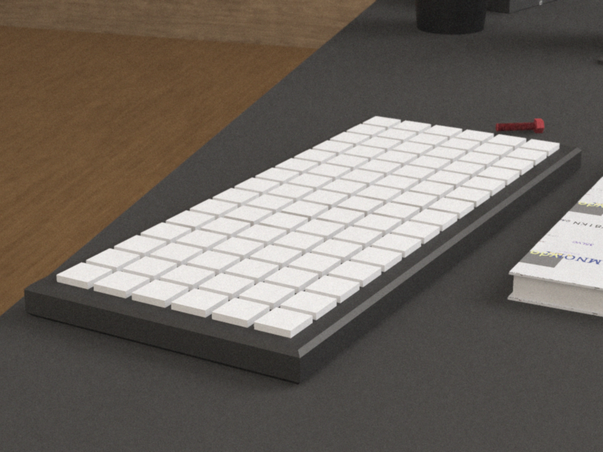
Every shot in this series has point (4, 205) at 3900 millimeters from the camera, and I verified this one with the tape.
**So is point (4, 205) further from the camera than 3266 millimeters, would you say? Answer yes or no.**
Yes

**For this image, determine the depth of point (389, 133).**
1003 millimeters

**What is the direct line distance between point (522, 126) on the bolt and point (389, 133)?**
134 millimeters

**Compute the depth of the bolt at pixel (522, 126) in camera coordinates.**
1080 millimeters

